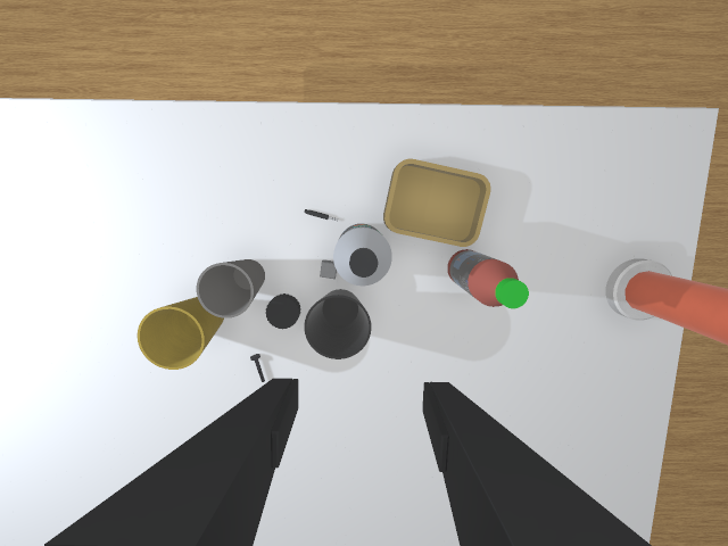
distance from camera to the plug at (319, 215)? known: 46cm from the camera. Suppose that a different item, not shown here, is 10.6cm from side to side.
46cm.
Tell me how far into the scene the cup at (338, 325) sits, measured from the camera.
48.8cm.
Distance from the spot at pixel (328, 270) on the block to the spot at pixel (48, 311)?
36cm.
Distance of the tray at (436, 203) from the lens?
46.4cm.
